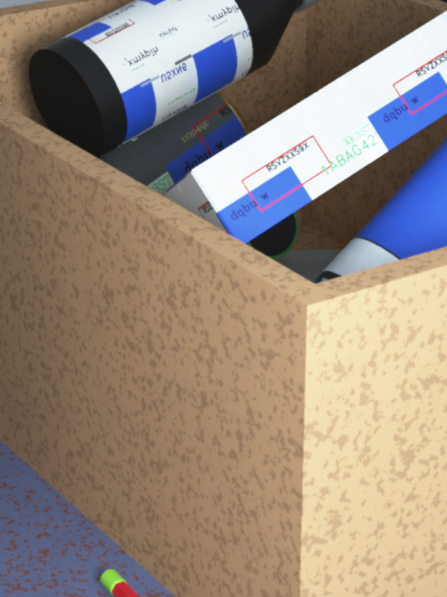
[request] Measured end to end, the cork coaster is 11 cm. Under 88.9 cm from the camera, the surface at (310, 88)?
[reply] no
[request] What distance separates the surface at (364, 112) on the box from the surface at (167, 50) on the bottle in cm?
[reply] 19.4
